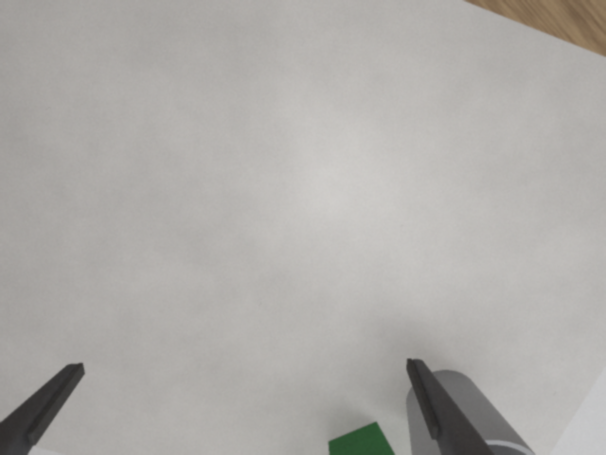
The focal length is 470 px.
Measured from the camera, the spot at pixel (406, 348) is 32.8 centimetres away.
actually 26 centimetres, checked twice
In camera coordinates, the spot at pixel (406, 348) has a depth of 26 centimetres.
